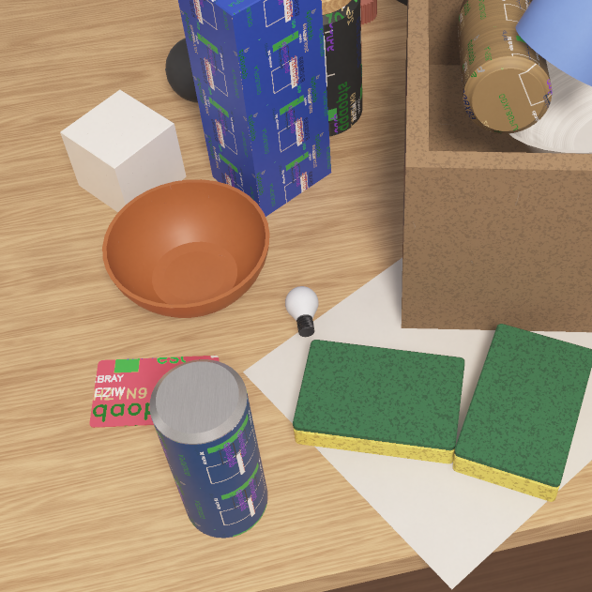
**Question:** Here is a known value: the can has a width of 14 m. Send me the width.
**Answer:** I think there's been a mix-up: it looks like 0.049 m, not 14 m.

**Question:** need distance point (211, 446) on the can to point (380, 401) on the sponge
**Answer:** about 0.158 m

